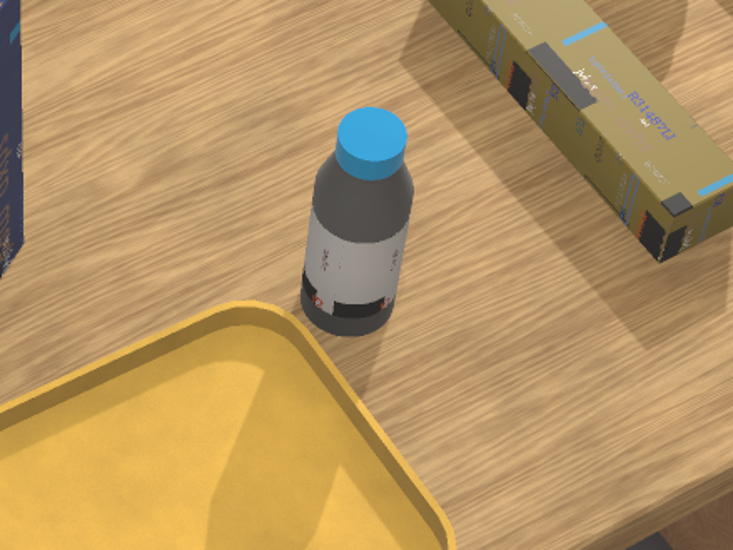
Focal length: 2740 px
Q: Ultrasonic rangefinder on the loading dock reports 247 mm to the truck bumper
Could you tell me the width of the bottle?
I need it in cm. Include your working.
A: Depth ≈ 121.1 cm
Endpoints: (311, 214), (406, 230)
Span in the image = √((406 - 311)² + (230 - 214)²) = 96 px
Physical span = depth × span in the image / focal length = 121.1 × 96 / 2740 = 4.2 cm
